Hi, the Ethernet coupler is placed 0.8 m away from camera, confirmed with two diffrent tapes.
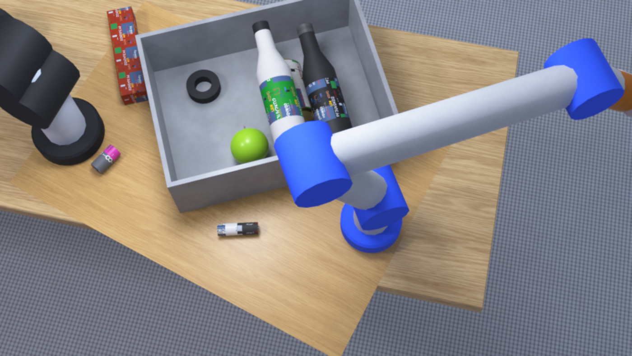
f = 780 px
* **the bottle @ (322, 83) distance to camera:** 1.3 m
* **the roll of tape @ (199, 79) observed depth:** 1.5 m
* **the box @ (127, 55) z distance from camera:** 1.4 m
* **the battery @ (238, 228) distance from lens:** 1.3 m
